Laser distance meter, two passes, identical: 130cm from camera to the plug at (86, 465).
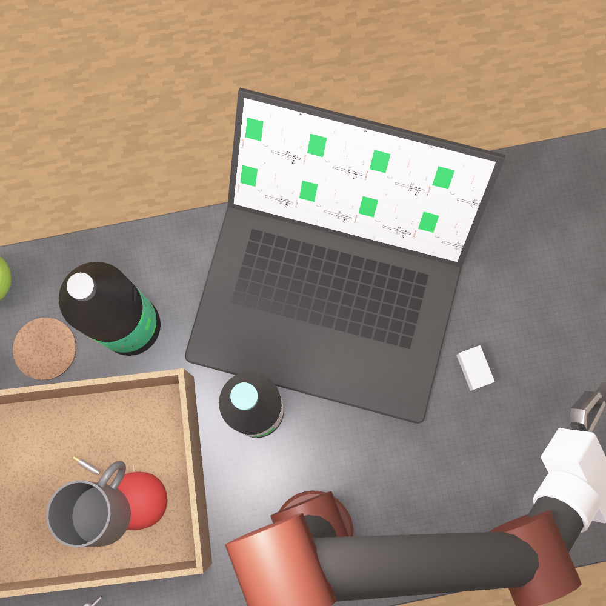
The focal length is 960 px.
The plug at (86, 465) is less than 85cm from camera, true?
No

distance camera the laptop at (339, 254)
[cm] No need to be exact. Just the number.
135

